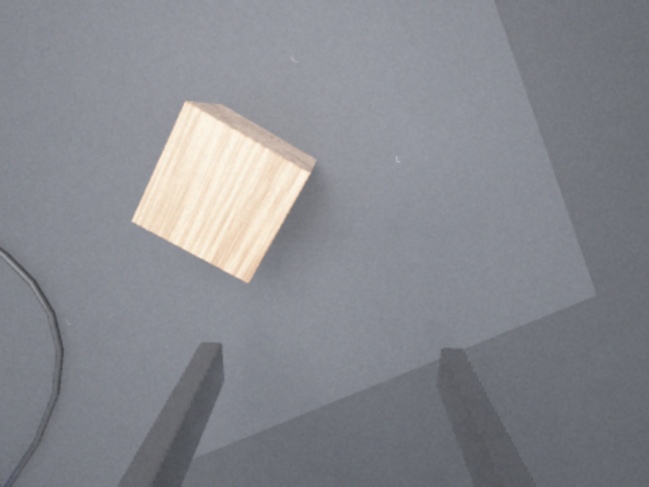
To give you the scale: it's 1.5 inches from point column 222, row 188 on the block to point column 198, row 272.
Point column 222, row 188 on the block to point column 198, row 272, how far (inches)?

1.5

